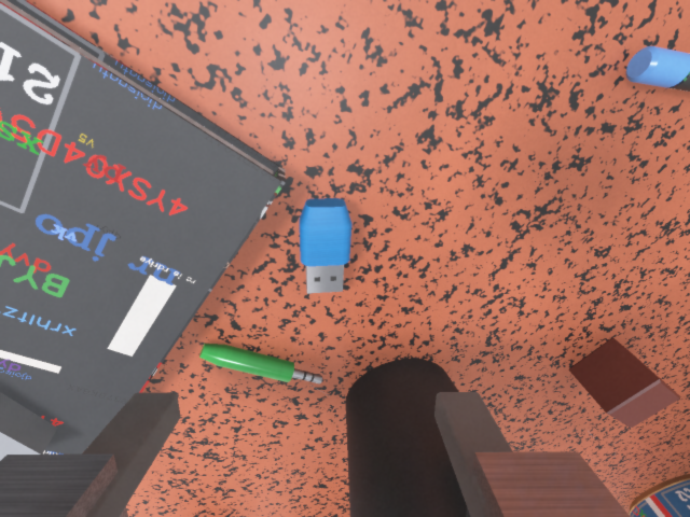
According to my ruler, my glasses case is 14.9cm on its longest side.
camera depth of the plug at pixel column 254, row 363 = 12.6cm
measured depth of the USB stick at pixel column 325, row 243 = 10.1cm
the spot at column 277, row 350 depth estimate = 13.3cm
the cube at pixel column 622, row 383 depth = 15cm
